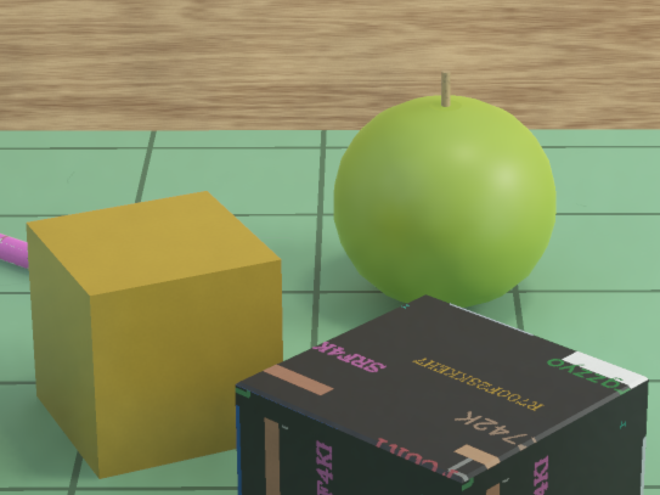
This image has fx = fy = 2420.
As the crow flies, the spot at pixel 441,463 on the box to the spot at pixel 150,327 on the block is 0.1 meters.
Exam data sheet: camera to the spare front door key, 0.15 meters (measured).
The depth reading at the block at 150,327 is 0.6 meters.
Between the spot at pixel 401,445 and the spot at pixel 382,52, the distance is 0.62 meters.
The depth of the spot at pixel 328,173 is 0.8 meters.
